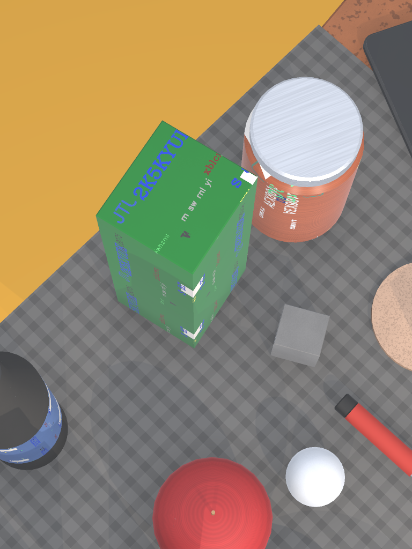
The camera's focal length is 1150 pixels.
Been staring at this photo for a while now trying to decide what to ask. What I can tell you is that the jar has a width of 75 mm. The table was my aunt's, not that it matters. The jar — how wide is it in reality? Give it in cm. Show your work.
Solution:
True size ≈ 7.5 cm (from the question)
So the width is 7.5 cm.
